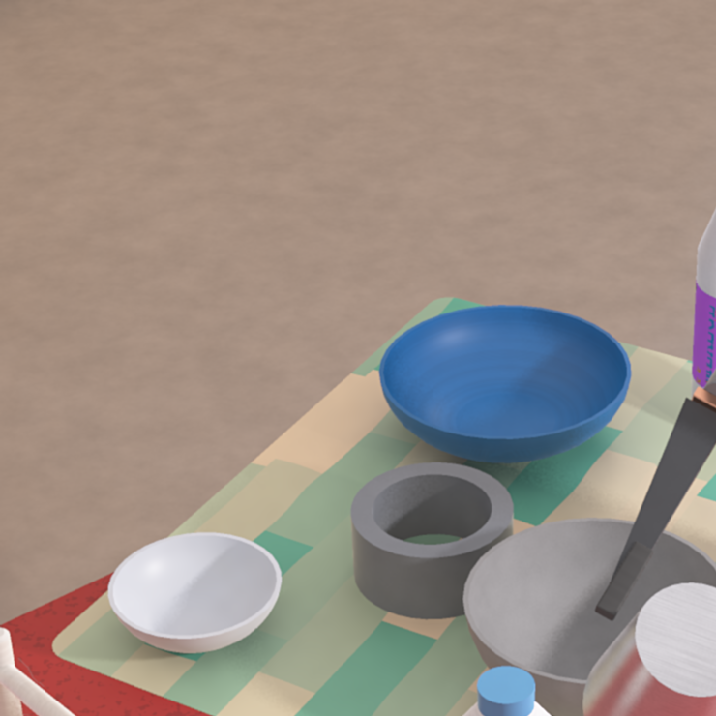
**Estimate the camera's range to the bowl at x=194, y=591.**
Its depth is about 1384 mm.

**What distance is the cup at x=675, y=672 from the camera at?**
The depth is 939 mm.

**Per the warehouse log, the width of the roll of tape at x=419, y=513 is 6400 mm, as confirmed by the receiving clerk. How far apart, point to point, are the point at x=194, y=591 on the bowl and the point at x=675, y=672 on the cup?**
My estimate is 519 mm.

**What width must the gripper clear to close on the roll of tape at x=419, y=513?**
Roughly 94 mm. The 6400 mm figure must have the wrong number or unit.

